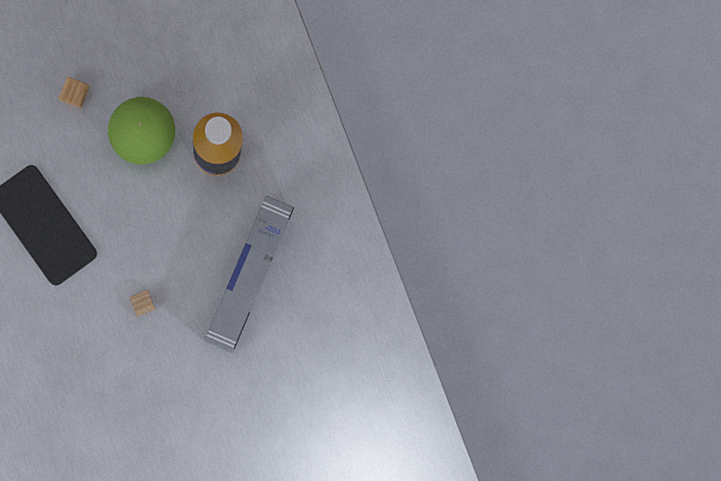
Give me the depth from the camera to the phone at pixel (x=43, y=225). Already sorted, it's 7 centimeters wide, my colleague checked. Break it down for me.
Actual size ≈ 7.0 cm (given)
Edges: (21, 241), (66, 208)
Size in pixels = √((66 - 21)² + (241 - 208)²) = 56 px
Focal length ≈ 1560 px
Distance = focal length × actual size / size in pixels = 1560 × 7.0 / 56 = 195.0 cm
